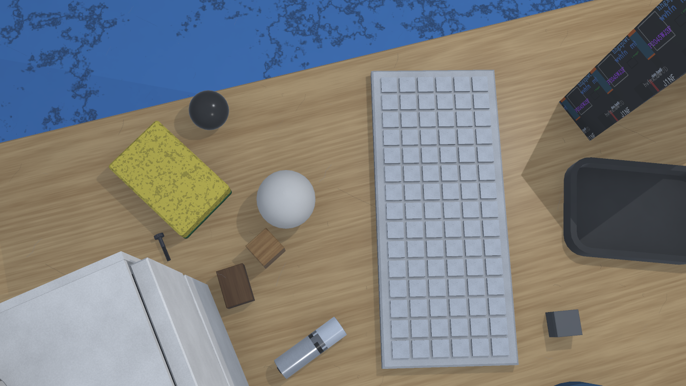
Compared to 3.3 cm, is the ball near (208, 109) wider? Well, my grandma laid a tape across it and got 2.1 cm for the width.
nope

